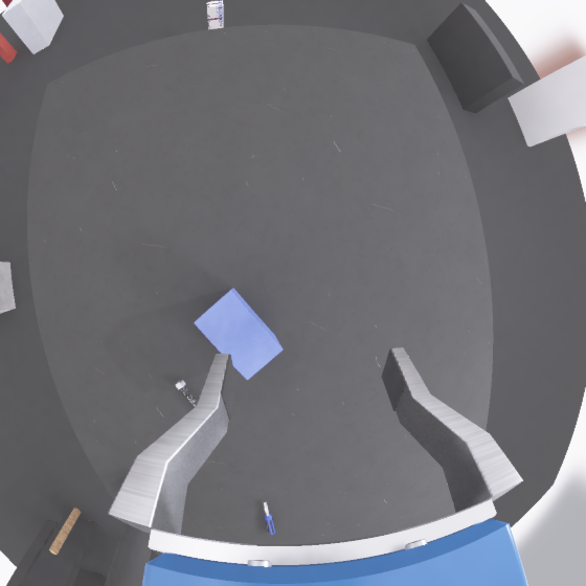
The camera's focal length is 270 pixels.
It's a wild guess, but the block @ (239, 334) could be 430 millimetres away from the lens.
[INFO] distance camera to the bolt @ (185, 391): 308 millimetres.
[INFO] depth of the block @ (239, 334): 253 millimetres.
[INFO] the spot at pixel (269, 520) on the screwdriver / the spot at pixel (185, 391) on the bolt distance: 279 millimetres.
